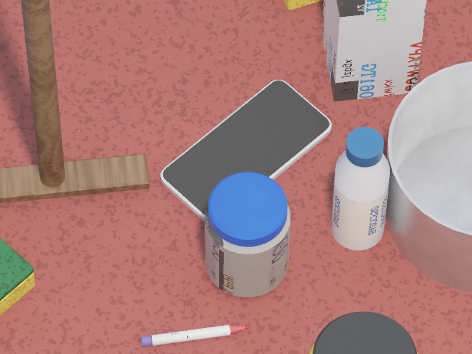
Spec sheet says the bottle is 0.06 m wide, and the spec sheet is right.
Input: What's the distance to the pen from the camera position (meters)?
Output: ~3.08 m.
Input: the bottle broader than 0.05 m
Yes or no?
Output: Yes.
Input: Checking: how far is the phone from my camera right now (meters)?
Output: ~3.21 m.
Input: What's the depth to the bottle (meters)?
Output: ~3.04 m.
